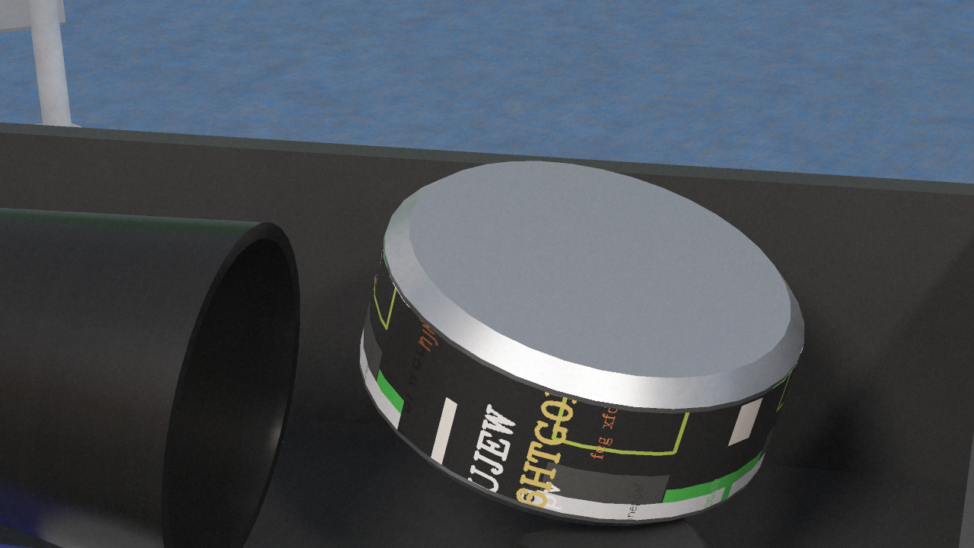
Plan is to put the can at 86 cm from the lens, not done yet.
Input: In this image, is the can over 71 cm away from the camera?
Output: No
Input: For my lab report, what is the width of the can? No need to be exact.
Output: The physical width of the can comes out to 8 cm.
